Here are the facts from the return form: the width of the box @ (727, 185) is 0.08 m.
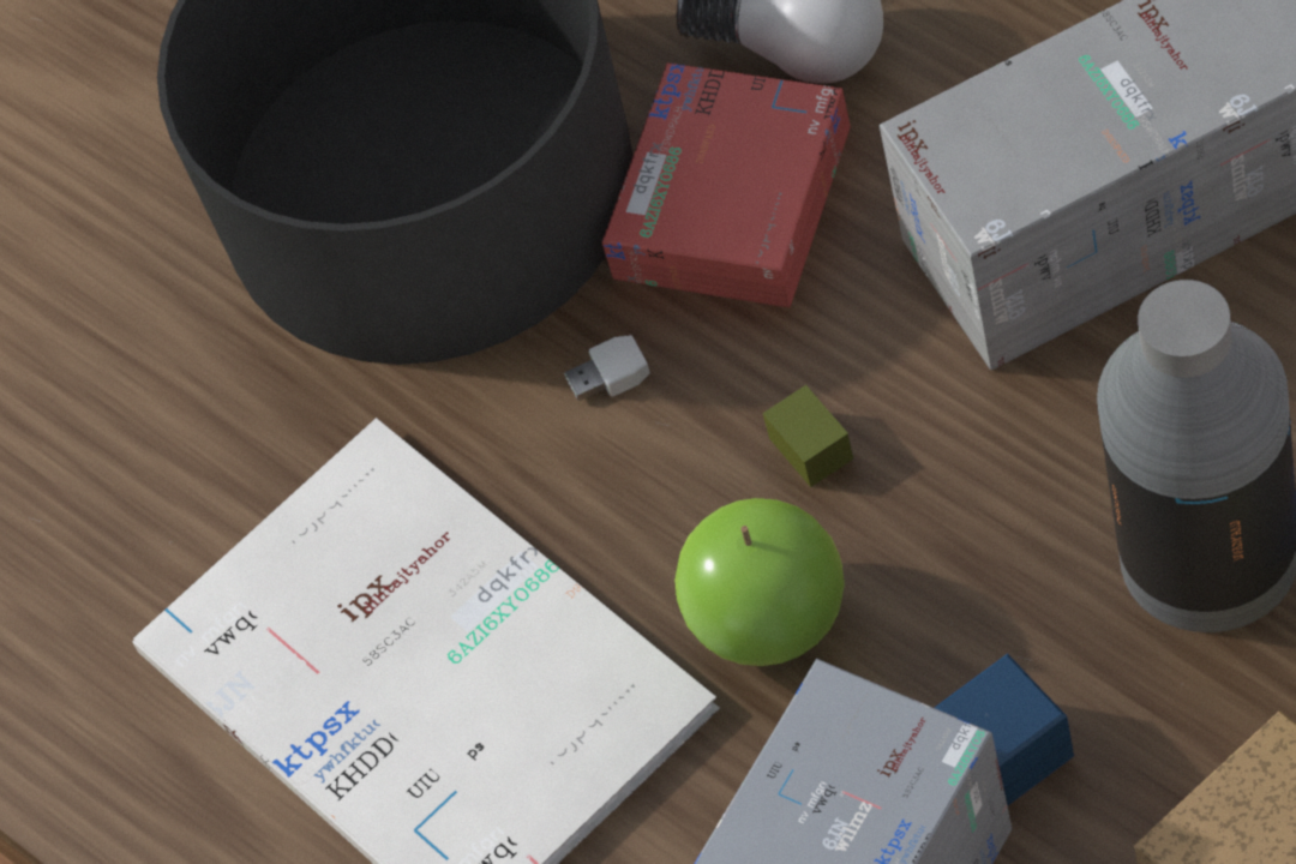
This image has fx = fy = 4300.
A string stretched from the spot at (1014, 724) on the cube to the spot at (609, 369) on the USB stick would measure 0.25 m.
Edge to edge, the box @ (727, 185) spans 0.08 m.
